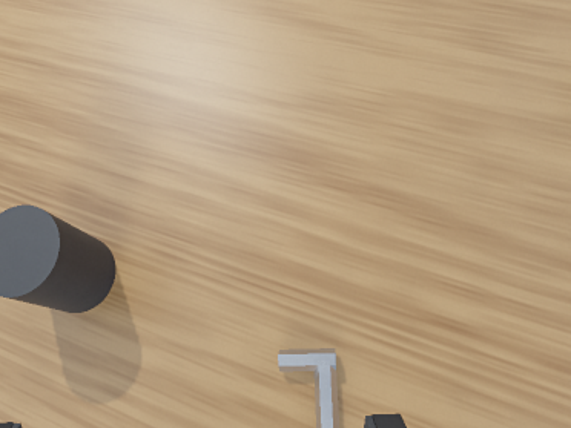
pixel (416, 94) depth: 21 cm
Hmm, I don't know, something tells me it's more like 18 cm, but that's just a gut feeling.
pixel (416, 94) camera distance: 21 cm
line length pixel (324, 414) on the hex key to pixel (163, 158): 13 cm
